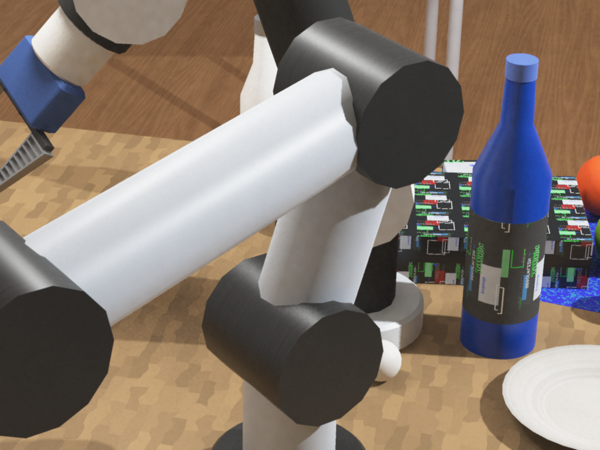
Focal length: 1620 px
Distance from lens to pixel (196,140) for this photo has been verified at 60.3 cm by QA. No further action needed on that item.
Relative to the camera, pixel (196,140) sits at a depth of 60.3 cm.
